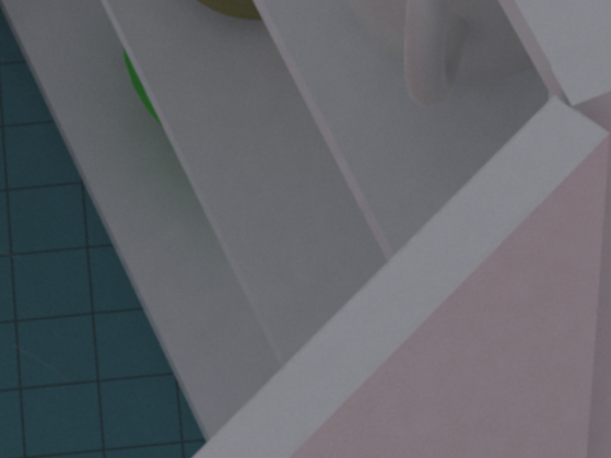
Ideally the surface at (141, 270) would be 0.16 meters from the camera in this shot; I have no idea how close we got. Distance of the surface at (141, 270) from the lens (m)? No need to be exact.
About 1.46 meters.

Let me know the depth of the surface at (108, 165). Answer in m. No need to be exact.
About 1.48 meters.

